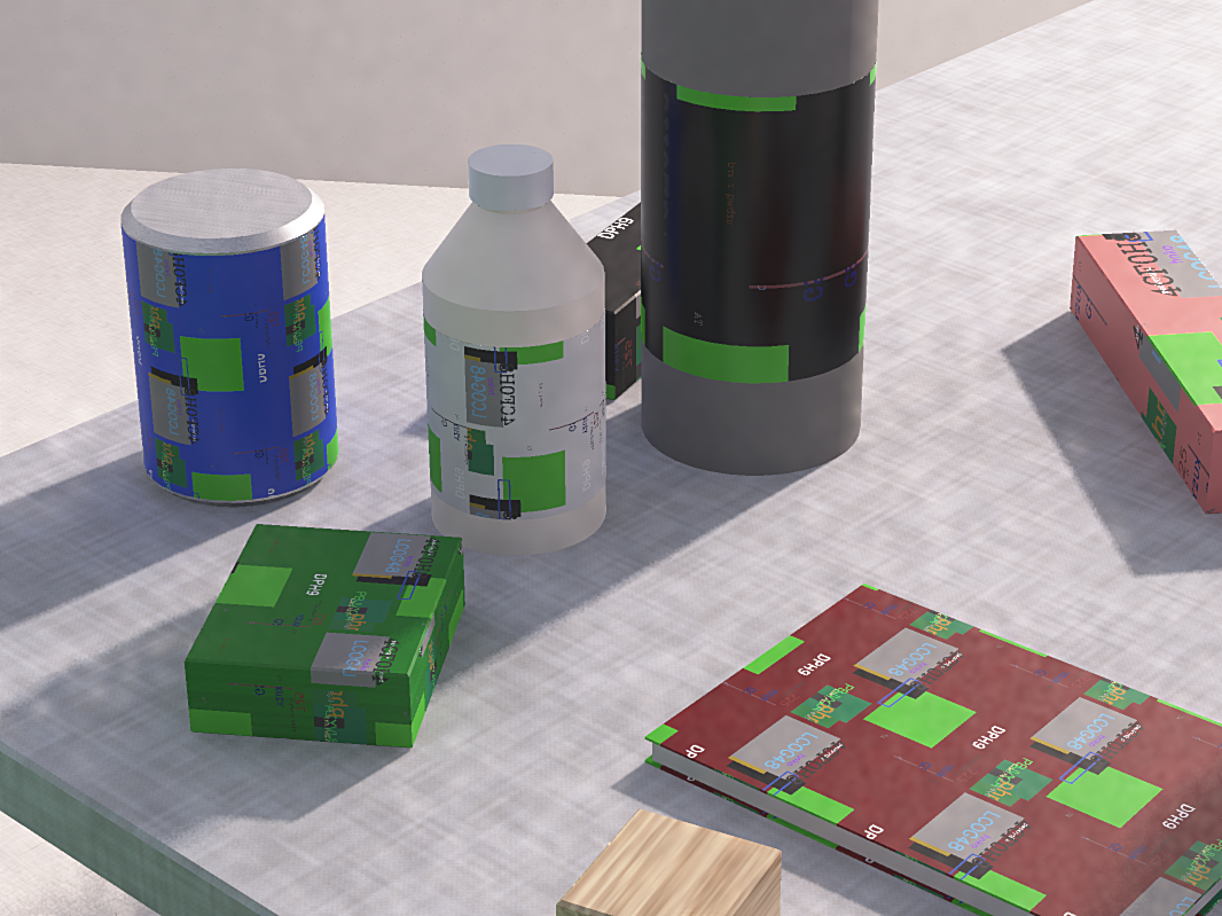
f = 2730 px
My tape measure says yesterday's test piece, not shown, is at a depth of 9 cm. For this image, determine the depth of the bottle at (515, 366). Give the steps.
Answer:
True size ≈ 15.0 cm
Endpoints: (508, 144), (522, 554)
Size in the image = √((522 - 508)² + (554 - 144)²) = 410 px
Distance from the camera = focal length · true size / size in the image = 2730 · 15.0 / 410 = 99.9 cm
